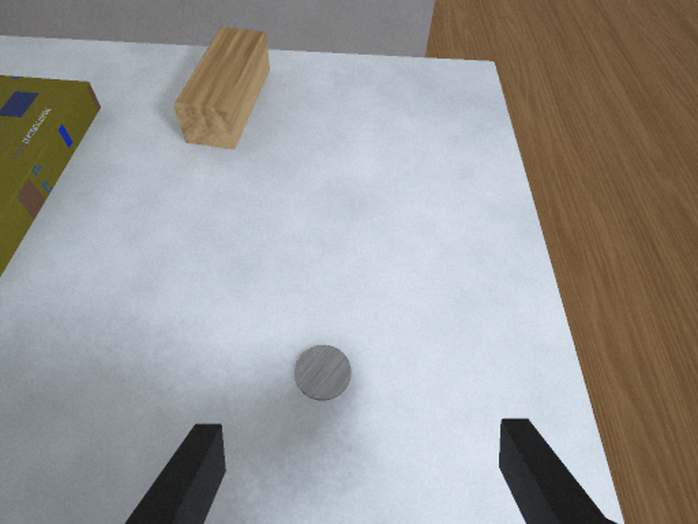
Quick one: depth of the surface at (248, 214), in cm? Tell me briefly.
It's about 25.5 cm away.
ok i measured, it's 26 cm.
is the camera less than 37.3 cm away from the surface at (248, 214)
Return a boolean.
true
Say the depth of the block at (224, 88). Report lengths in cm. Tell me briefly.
27.6 cm from the camera.
